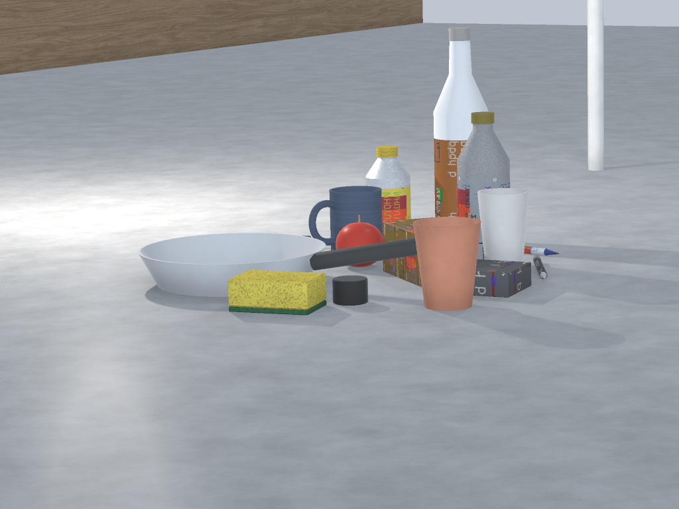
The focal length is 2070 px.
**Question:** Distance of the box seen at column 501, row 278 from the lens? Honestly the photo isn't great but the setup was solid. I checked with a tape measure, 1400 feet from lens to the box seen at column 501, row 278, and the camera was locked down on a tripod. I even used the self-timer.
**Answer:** About 8.2 feet, going by the photo. Is 1400 feet a typo?

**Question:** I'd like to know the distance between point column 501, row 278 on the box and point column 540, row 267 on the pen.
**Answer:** 0.5 feet

